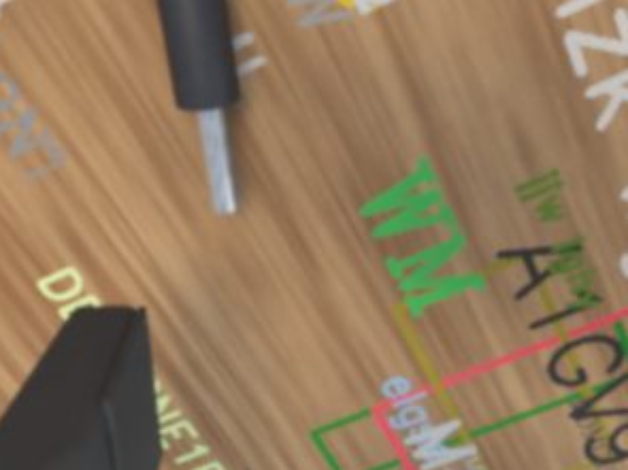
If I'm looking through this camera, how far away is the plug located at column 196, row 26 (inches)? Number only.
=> 4.3
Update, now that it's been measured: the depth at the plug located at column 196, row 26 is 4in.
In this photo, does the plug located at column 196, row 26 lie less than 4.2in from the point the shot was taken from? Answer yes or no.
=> Yes
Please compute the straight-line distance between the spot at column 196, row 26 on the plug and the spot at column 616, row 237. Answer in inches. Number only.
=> 2.8
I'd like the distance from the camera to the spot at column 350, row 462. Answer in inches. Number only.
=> 5.8
